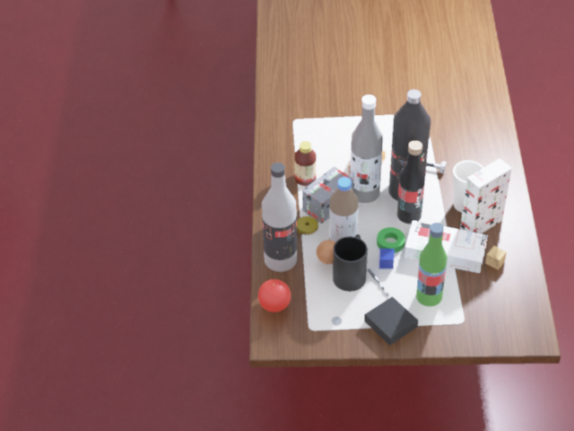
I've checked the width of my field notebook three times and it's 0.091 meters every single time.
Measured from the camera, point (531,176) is 3.78 meters away.
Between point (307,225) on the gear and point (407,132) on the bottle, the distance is 0.33 meters.
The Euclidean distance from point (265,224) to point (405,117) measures 0.41 meters.
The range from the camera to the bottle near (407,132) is 2.69 meters.
